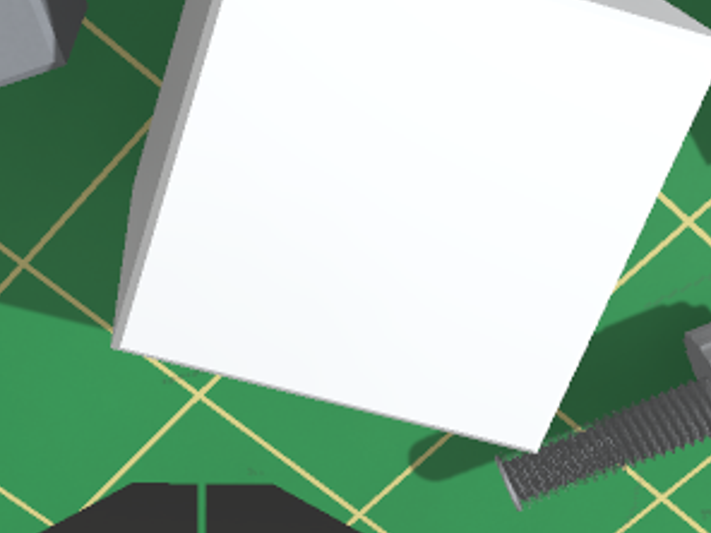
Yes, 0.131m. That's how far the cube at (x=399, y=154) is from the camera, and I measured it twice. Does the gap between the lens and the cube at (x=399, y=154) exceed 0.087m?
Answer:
yes
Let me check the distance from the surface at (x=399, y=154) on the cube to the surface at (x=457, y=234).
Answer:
0.012m
